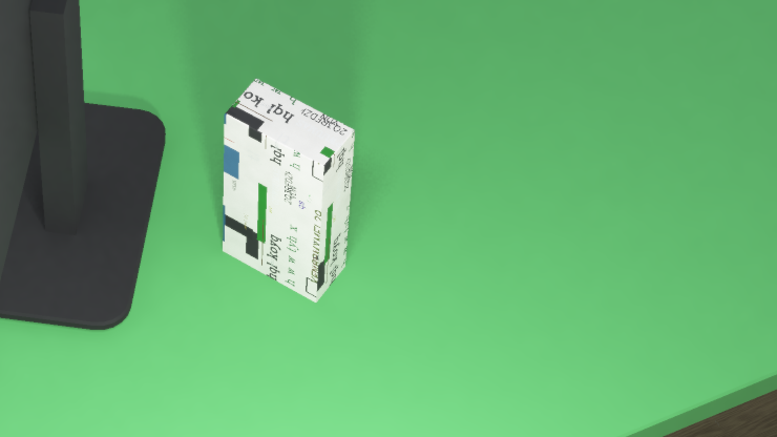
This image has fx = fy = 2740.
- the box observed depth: 2.08 m
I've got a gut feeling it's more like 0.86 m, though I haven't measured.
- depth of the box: 2.08 m
